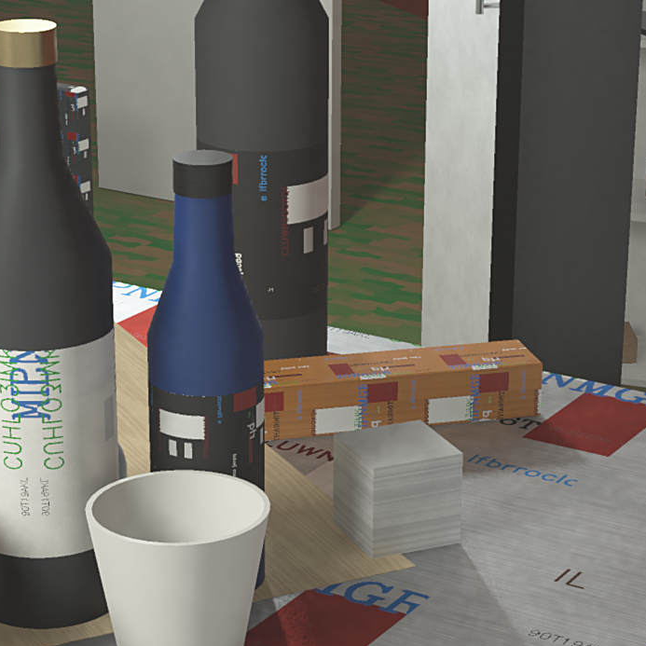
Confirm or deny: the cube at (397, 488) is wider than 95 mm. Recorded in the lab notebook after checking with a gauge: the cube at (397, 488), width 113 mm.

yes

